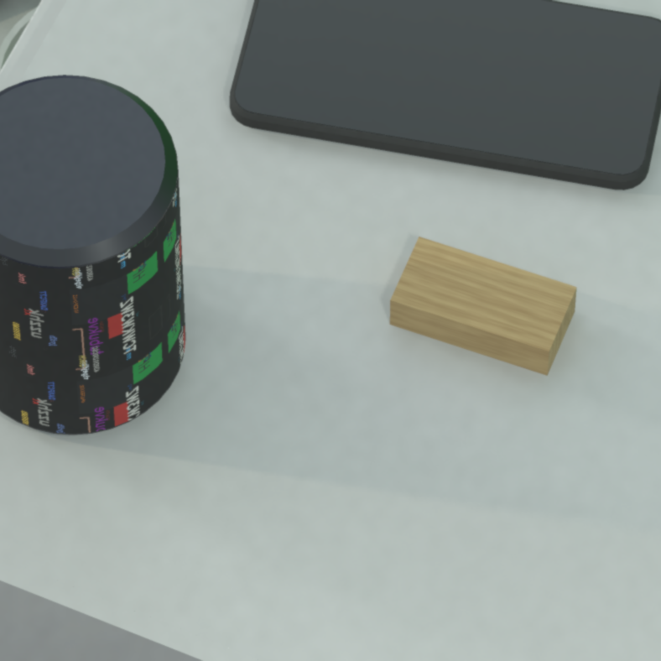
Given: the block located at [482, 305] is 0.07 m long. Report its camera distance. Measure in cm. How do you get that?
Real size ≈ 7.0 cm (your figure)
Endpoints: (400, 279), (565, 332)
Apparent size = √((565 − 400)² + (332 − 279)²) = 173 px
Focal length ≈ 5020 px
Depth = focal length × real size ÷ apparent size = 5020 × 7.0 ÷ 173 = 203.1 cm
